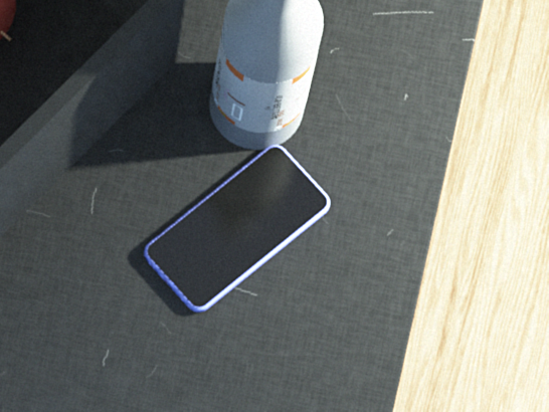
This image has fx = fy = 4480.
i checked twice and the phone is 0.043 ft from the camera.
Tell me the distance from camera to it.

I think there's been a mix-up: it looks like 11.8 ft, not 0.043 ft.

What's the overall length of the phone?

Roughly 0.5 ft

